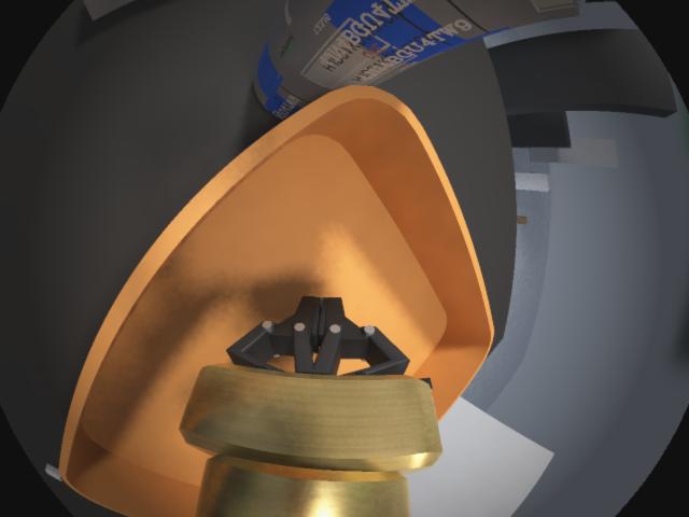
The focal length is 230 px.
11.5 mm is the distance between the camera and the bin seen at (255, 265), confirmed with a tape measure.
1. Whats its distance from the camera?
About 11.5 centimetres, going by the photo. Is 11.5 mm a typo?
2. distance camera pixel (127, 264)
~8.1 centimetres.
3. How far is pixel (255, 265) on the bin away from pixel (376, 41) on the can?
~11 centimetres.
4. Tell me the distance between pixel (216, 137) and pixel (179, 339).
~10.8 centimetres.
